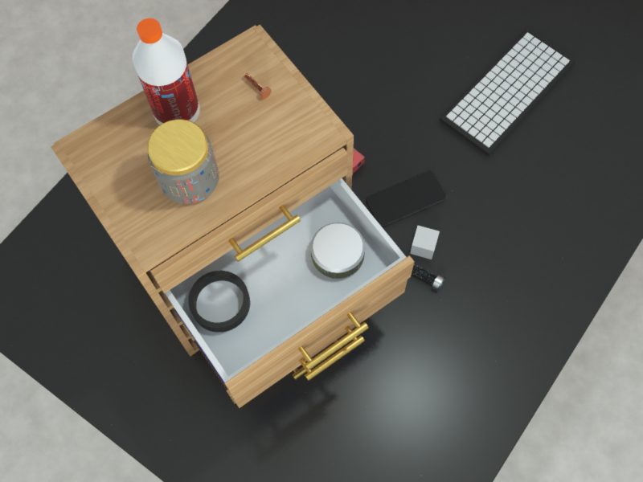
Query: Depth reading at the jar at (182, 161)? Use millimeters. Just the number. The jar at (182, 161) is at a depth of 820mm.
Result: 820
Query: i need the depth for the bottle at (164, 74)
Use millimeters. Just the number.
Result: 826
